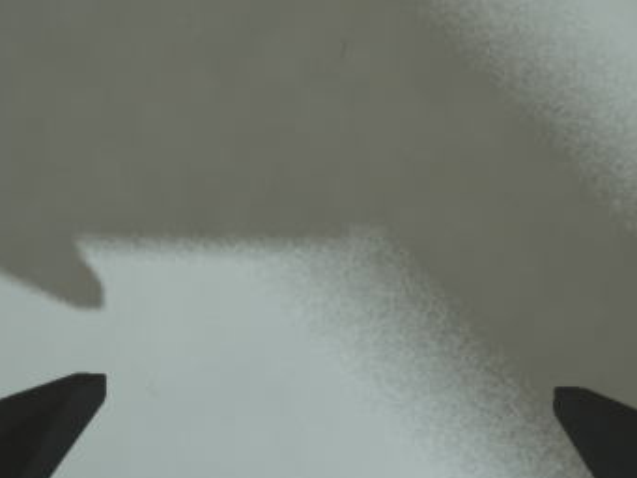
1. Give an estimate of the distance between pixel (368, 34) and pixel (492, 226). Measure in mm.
67 mm
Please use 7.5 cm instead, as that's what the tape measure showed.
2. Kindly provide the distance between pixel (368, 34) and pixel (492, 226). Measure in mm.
75 mm
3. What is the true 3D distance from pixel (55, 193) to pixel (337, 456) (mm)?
120 mm
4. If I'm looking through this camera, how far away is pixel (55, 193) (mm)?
191 mm
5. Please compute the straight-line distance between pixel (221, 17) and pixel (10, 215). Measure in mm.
92 mm
